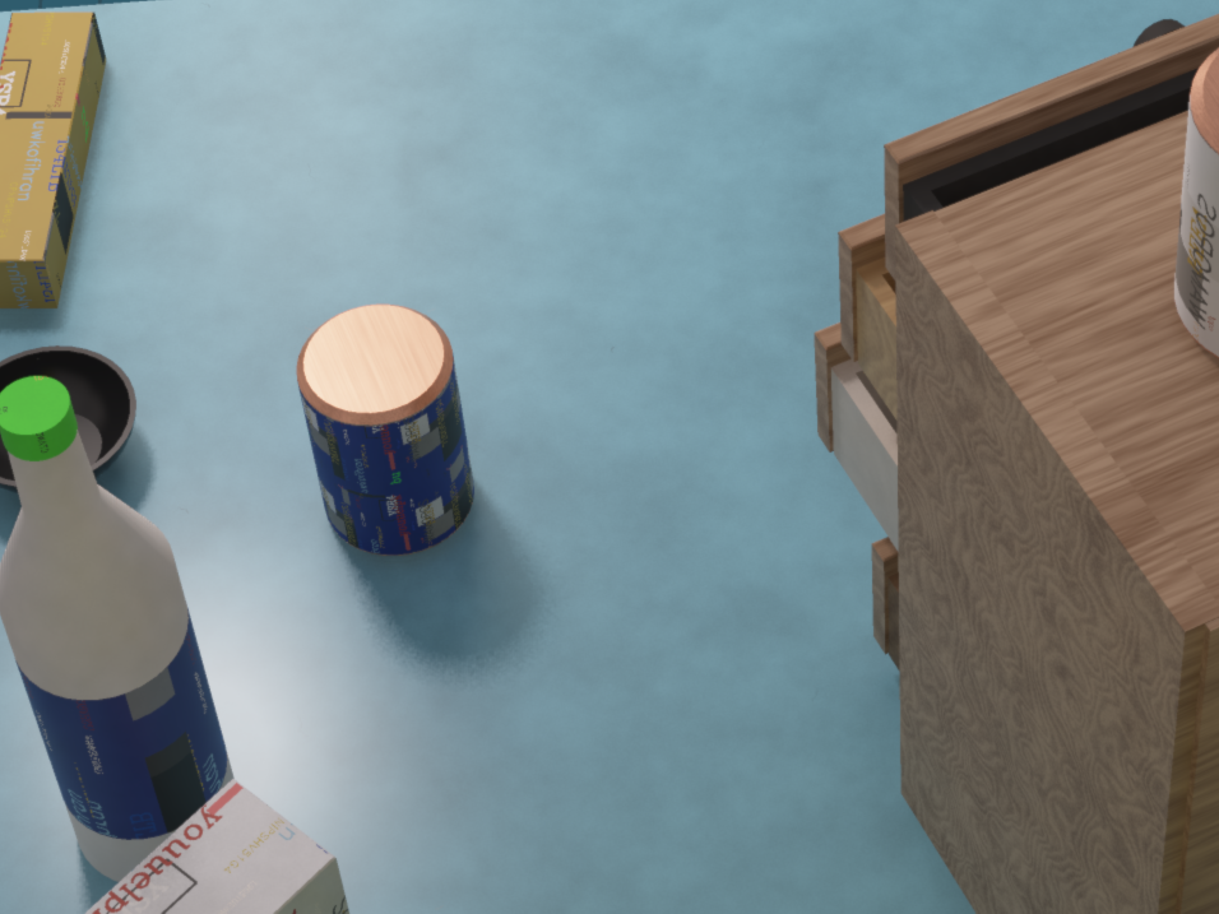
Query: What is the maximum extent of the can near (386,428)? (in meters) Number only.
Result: 0.13
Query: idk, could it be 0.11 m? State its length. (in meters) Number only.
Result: 0.13
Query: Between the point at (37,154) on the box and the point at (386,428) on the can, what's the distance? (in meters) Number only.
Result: 0.32
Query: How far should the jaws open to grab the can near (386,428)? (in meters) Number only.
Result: 0.07
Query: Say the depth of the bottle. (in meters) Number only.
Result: 1.46
